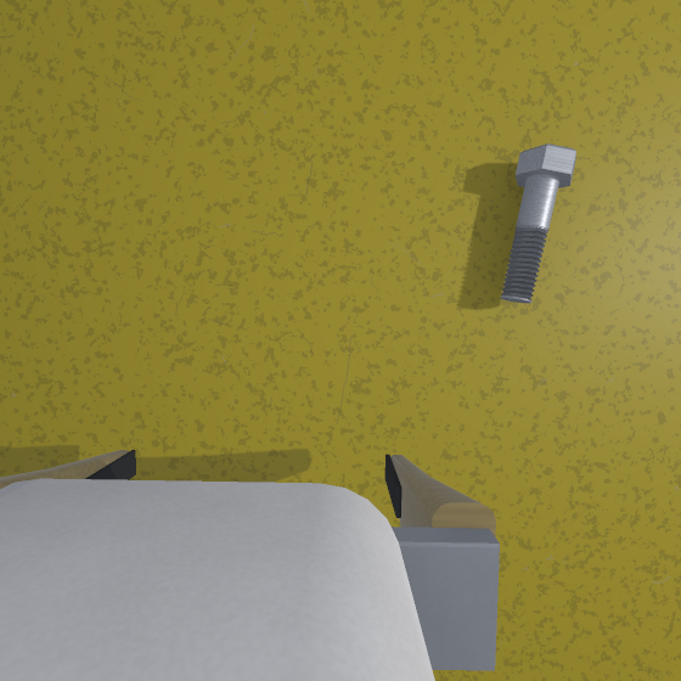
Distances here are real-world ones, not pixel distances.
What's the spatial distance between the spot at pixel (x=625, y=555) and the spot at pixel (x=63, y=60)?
Approx. 314 mm
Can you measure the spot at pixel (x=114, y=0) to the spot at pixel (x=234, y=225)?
Approx. 99 mm
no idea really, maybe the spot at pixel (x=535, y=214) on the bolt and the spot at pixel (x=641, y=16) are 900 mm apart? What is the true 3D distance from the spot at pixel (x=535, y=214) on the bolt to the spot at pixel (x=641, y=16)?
Approx. 95 mm
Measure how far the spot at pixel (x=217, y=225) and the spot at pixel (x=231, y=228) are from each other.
Approx. 6 mm
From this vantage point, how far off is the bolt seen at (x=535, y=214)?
Approx. 142 mm
